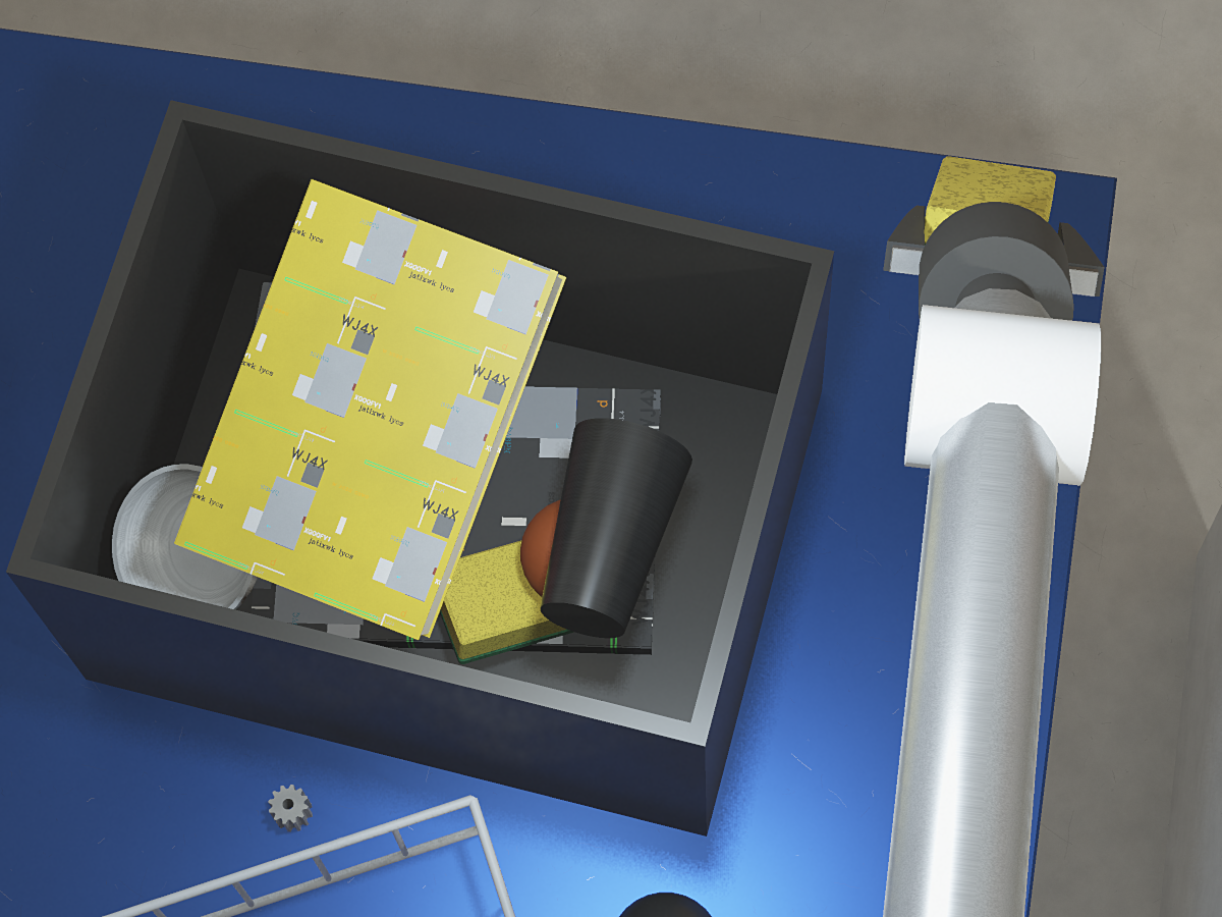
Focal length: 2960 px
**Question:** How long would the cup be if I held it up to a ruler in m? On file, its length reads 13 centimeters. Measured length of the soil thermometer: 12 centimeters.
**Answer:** 0.13 m.

